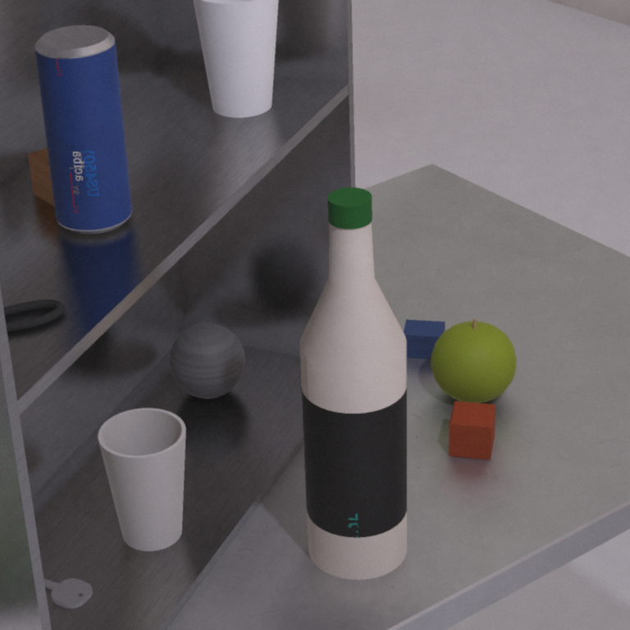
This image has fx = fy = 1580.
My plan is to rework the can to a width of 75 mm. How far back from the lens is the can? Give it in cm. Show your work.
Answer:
Actual size ~ 5.2 cm
Opposite edges: (46, 134), (123, 124)
Apparent size = sqrt((123 - 46)**2 + (134 - 124)**2) = 78 px
Distance from the camera = focal length * actual size / apparent size = 1580 * 5.2 / 78 = 105.3 cm
